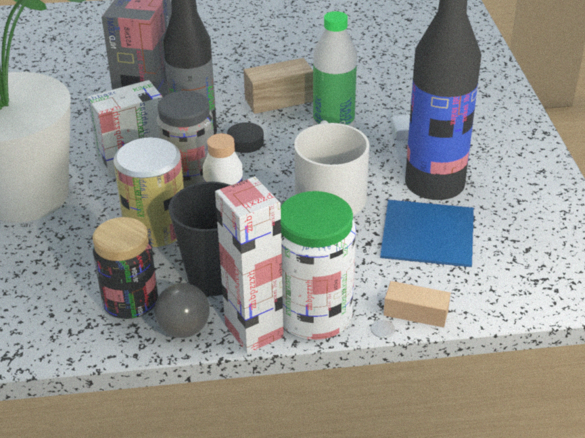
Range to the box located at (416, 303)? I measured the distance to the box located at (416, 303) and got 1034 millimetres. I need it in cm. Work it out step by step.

Distance = 103.4 cm (as stated)
There's nothing to calculate: the depth is 103.4 cm.
